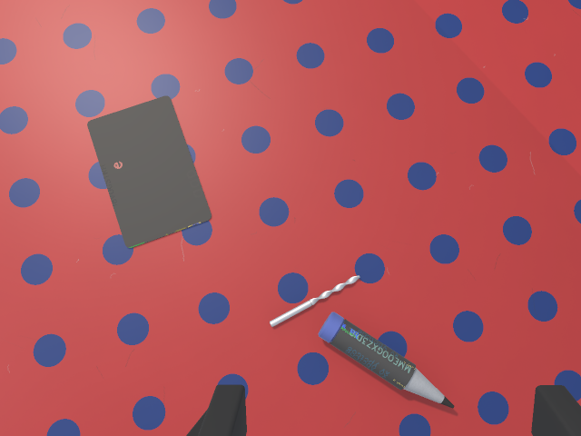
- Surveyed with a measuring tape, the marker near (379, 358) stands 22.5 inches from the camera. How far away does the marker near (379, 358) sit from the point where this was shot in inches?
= 22.5
